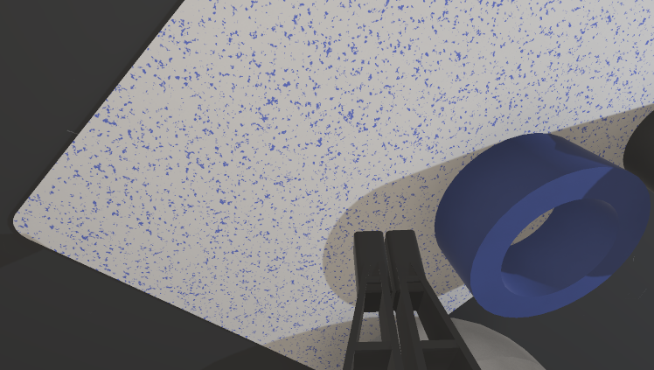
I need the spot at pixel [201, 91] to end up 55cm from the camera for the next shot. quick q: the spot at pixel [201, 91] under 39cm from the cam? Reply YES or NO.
YES
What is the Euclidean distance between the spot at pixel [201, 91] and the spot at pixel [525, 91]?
18cm
